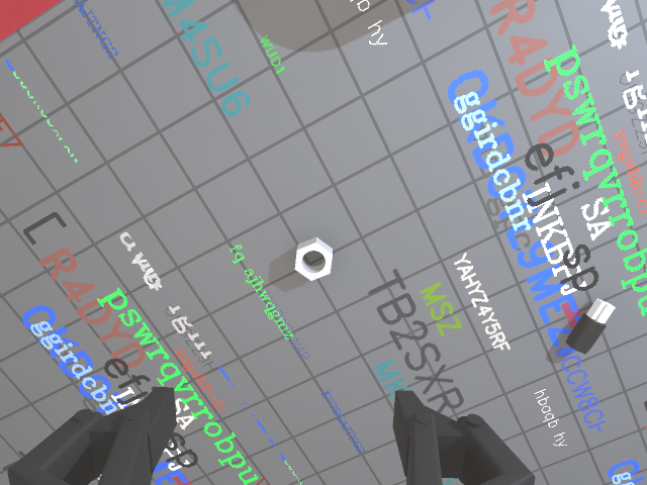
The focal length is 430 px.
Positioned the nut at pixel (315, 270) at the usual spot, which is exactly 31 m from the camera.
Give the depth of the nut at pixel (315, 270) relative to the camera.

Roughly 31.3 centimetres. The 31 m figure must have the wrong number or unit.

